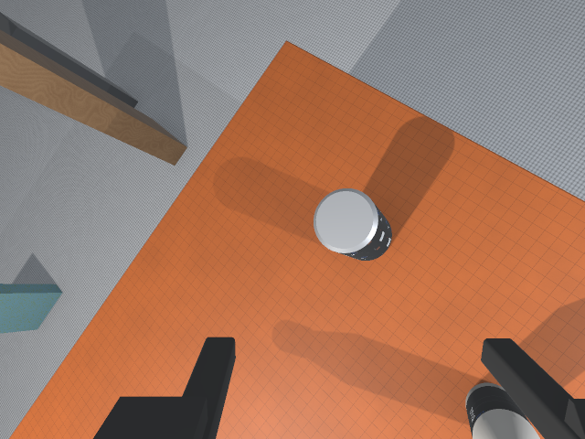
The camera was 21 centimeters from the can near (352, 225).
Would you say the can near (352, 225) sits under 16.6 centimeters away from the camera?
No

